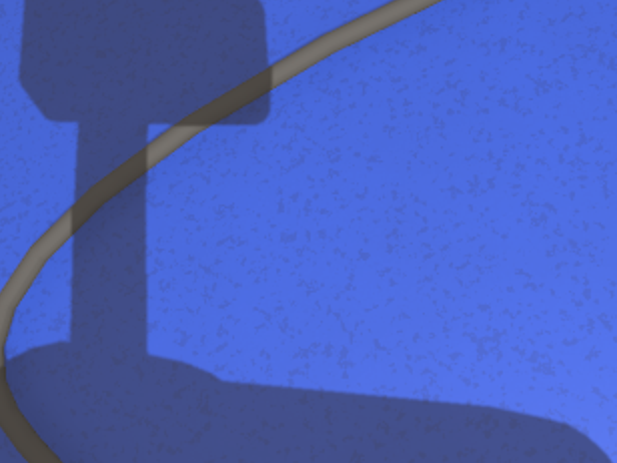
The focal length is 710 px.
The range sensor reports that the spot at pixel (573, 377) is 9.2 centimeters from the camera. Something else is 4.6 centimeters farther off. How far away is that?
13.8 centimeters.
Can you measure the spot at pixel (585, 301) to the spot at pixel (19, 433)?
Around 8.2 centimeters.
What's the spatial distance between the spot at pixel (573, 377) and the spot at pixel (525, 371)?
Around 0.6 centimeters.
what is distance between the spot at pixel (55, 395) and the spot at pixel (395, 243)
Around 5.6 centimeters.
